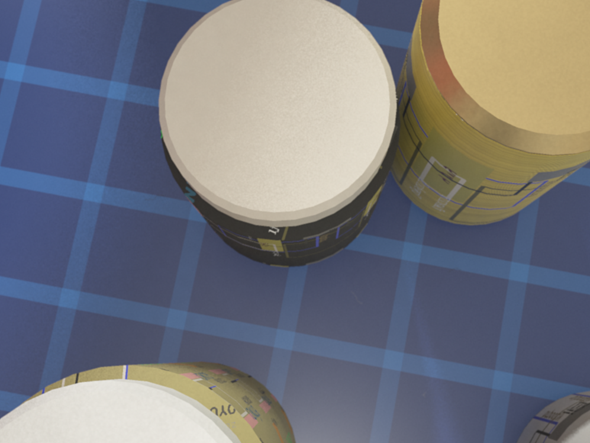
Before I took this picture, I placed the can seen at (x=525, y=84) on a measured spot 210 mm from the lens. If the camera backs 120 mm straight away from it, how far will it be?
That would be 330 mm.

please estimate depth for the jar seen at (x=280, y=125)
Relative to the camera, the jar seen at (x=280, y=125) sits at a depth of 233 mm.

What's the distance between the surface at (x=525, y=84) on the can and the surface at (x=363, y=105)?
As the crow flies, the surface at (x=525, y=84) on the can to the surface at (x=363, y=105) is 45 mm.

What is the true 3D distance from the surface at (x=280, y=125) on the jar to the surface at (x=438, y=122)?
The segment joining the surface at (x=280, y=125) on the jar and the surface at (x=438, y=122) has a length of 43 mm.

